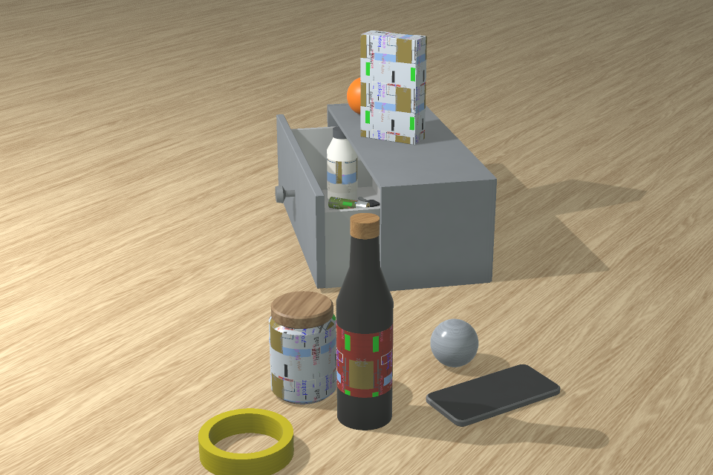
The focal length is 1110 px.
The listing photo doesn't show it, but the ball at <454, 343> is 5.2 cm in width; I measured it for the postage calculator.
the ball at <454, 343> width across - 5.2 cm
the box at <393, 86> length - 15.3 cm
